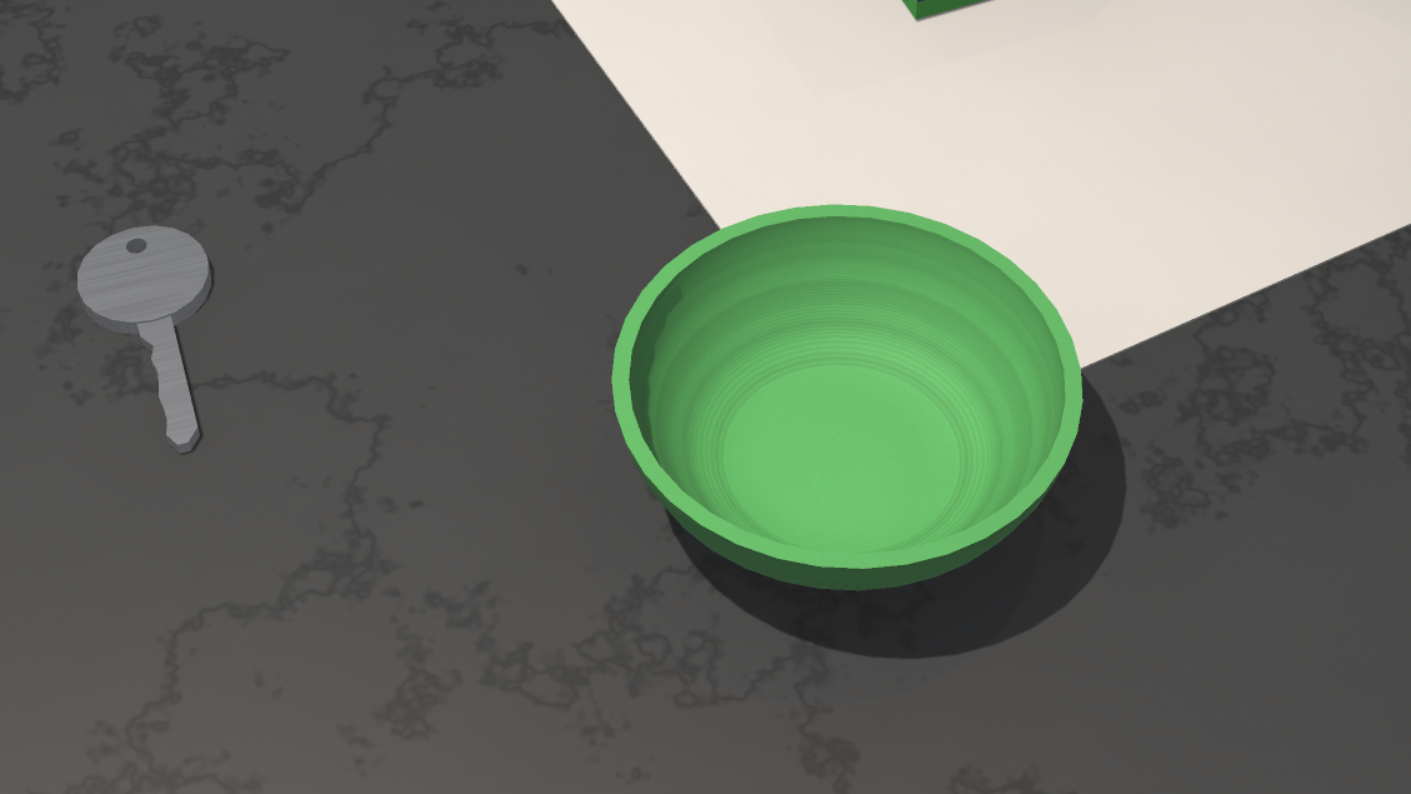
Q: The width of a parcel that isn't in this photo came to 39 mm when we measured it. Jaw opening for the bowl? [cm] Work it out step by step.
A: Distance ≈ 40.5 cm
Opposite edges: (614, 397), (1081, 397)
Size in pixels = 1081 - 614 = 467 px
Focal length ≈ 2340 px
Real size = distance × size in pixels / focal length = 40.5 × 467 / 2340 = 8.1 cm
